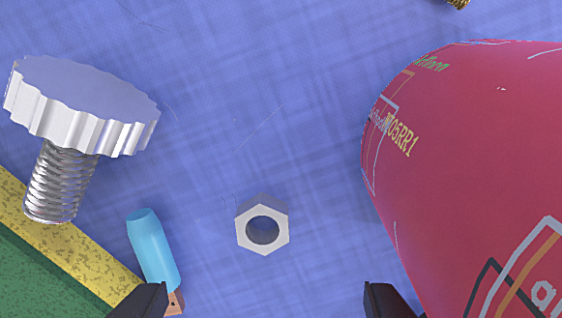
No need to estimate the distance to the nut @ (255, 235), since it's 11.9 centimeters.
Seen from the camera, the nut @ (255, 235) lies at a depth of 11.9 centimeters.
